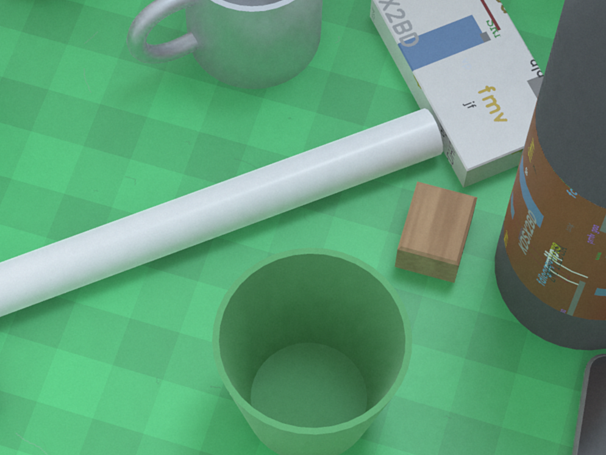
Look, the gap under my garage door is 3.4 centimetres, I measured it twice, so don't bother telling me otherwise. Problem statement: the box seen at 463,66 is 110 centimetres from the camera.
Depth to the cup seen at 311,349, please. 104.1 centimetres
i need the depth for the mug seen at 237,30 105.7 centimetres
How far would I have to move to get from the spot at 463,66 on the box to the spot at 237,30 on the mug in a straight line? 14.4 centimetres
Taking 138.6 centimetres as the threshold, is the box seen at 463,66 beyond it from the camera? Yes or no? no
